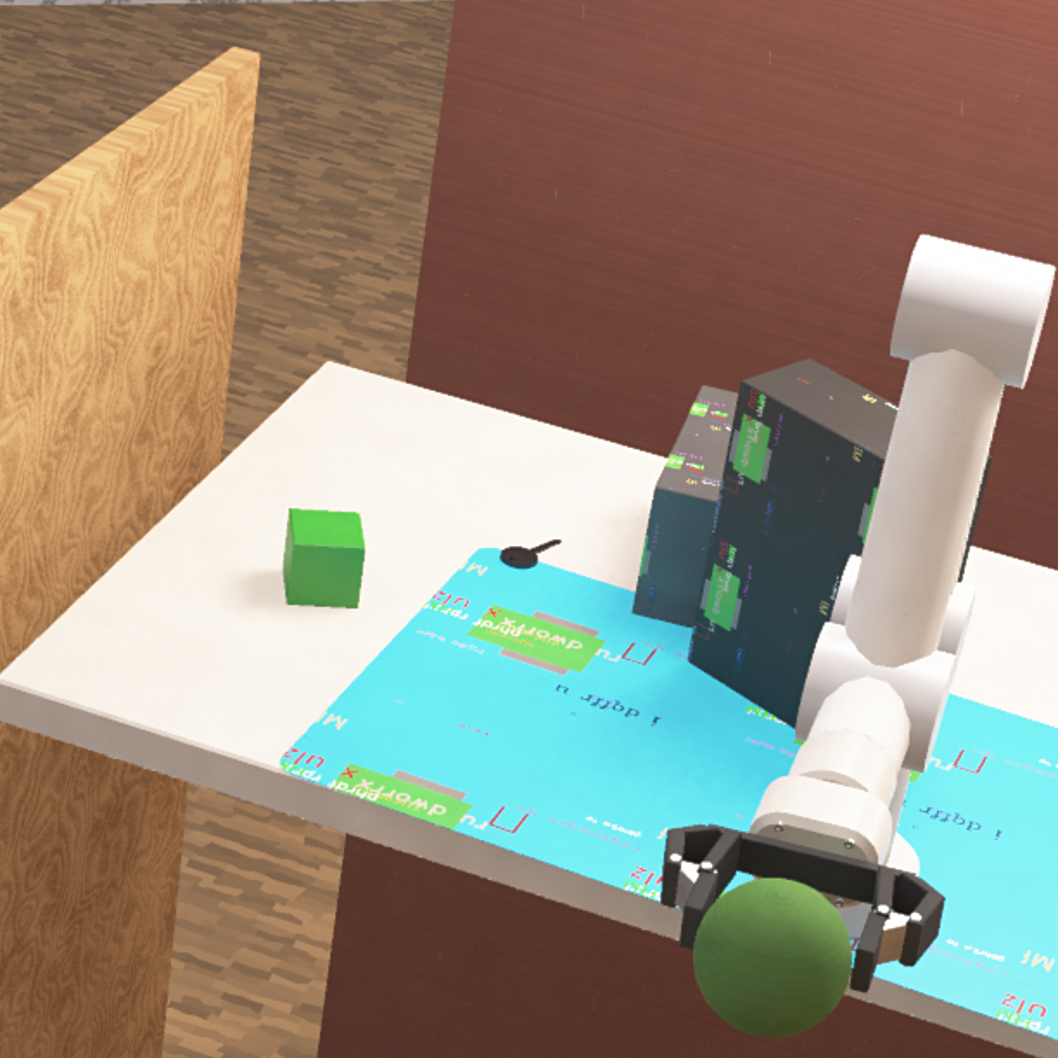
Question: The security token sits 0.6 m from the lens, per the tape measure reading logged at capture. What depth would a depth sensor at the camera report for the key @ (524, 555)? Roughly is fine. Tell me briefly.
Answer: Around 2 m.

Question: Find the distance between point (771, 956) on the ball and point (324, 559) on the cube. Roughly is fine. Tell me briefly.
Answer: Straight line: 0.6 m.

